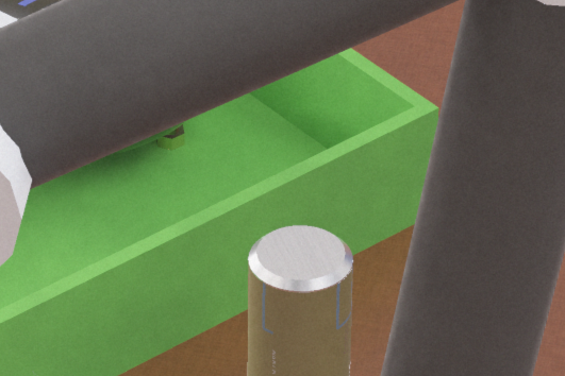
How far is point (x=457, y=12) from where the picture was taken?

2.3 m.

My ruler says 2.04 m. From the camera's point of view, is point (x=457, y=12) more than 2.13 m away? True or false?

False.

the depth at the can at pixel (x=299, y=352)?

1.68 m.

